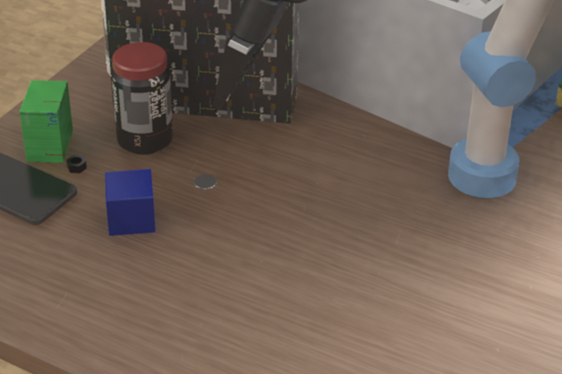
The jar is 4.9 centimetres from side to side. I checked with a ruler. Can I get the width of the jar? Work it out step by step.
True span = 4.9 cm (your figure)
Answer: 4.9 cm
